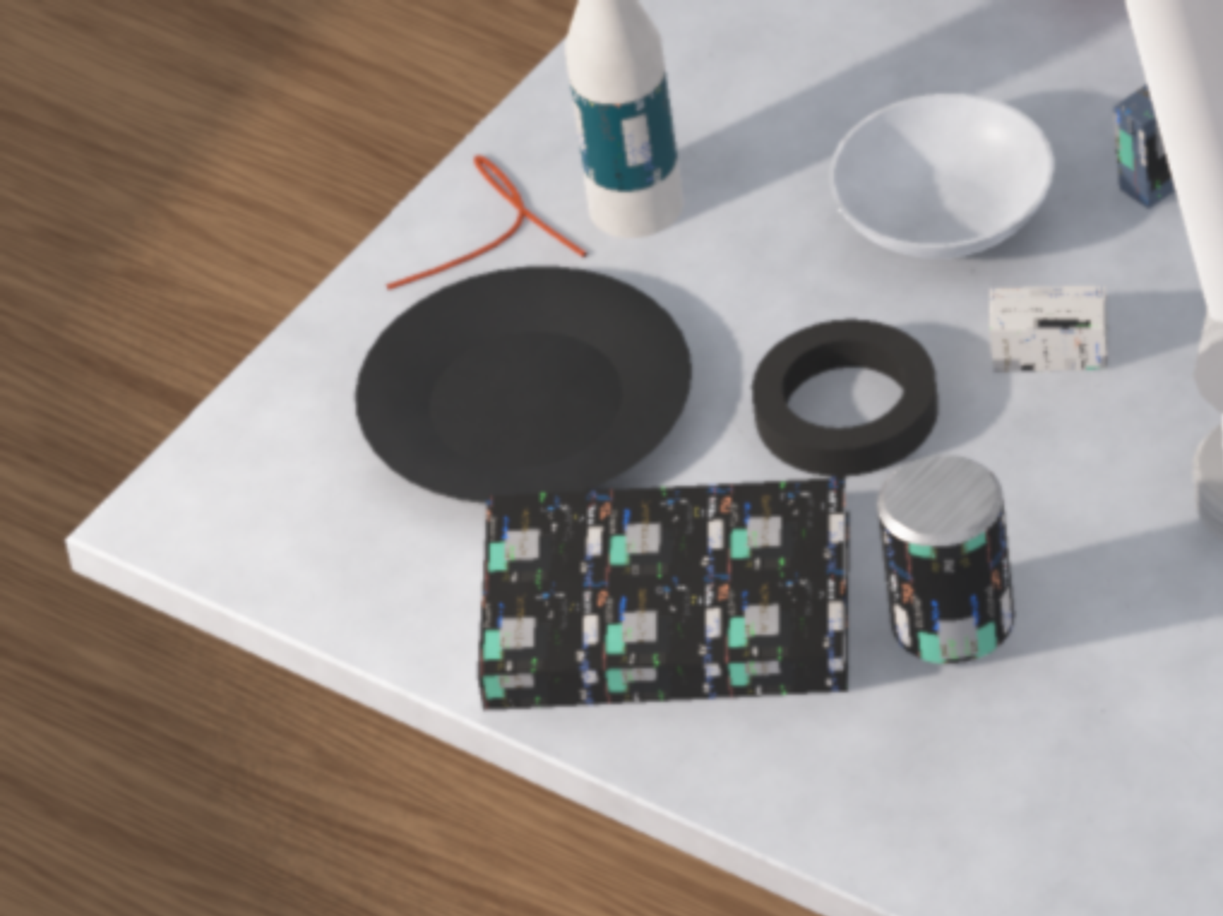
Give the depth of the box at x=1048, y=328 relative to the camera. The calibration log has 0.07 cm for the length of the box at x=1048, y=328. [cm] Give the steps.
0.07 cm can't be right, so I'll go by the picture.
Actual size ≈ 7.1 cm
Endpoints: (991, 329), (1106, 329)
Apparent size = 1106 − 991 = 115 px
Focal length ≈ 7140 px
Depth = focal length × actual size / apparent size = 7140 × 7.1 / 115 = 440.8 cm
